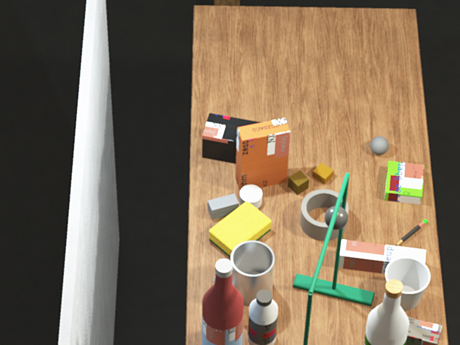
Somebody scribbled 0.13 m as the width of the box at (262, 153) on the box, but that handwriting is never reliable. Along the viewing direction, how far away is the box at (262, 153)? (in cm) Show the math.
Physical size ≈ 10.9 cm
Edges: (236, 153), (288, 155)
Size in the image = sqrt((288 - 236)^2 + (155 - 153)^2) = 52 px
Focal length ≈ 1630 px
Depth = focal length * physical size / size in the image = 1630 * 10.9 / 52 = 341.7 cm
